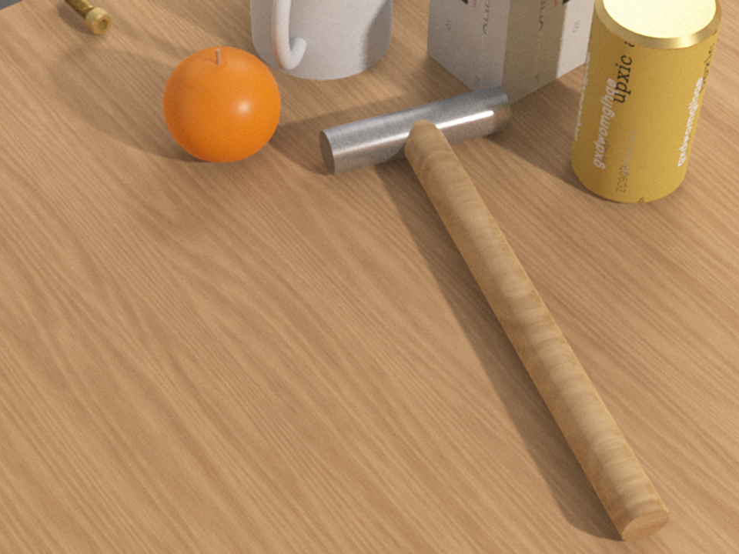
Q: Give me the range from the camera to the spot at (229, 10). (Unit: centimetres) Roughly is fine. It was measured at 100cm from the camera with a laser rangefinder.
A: 100cm
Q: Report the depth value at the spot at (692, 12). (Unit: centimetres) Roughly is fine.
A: 82cm
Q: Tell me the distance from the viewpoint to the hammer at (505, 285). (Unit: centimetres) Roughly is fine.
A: 82cm
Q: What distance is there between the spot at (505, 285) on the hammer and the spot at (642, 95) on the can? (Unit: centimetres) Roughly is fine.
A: 12cm
